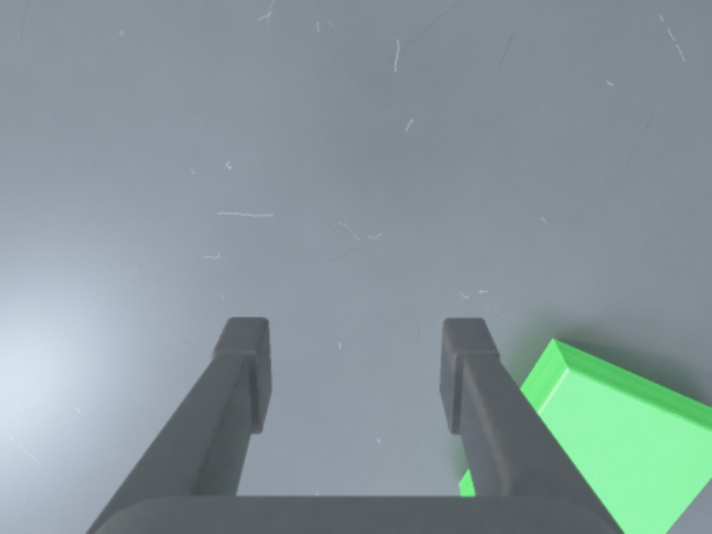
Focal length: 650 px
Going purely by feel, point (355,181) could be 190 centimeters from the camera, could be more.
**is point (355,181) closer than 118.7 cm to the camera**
yes

